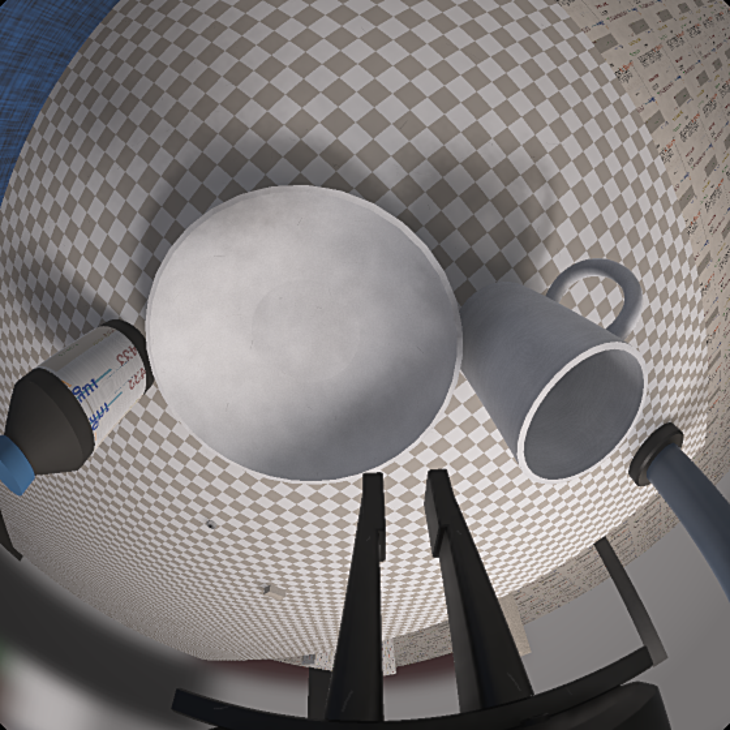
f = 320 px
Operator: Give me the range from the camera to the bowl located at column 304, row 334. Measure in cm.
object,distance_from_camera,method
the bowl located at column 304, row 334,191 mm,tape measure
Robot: 19.1 centimetres.
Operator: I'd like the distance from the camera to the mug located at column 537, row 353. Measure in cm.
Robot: 11.3 centimetres.
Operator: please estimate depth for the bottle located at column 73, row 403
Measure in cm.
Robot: 11.7 centimetres.
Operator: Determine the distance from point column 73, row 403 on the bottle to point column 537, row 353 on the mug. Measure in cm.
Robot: 22.2 centimetres.
